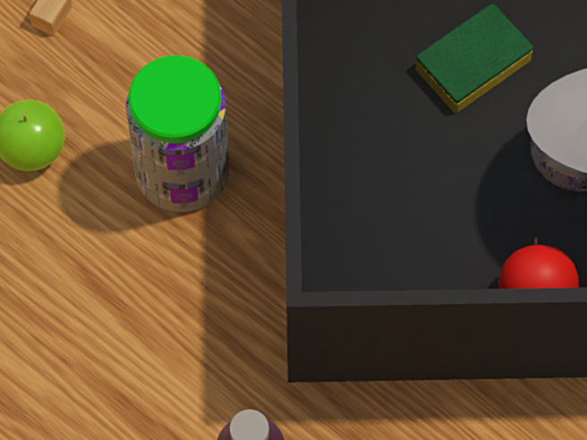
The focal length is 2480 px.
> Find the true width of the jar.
0.08 meters
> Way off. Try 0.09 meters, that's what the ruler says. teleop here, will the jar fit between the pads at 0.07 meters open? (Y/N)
N
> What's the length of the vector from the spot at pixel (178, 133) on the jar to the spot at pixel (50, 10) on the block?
0.29 meters
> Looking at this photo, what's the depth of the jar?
2.28 meters
